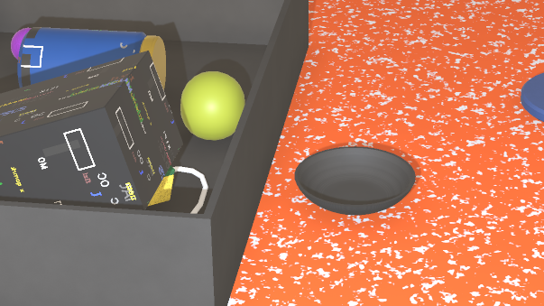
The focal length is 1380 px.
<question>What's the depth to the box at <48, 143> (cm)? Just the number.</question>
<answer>115</answer>
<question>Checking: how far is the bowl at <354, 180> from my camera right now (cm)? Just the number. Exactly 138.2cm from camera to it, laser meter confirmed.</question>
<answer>138.2</answer>
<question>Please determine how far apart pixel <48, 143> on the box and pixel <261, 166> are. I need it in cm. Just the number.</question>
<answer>26.7</answer>
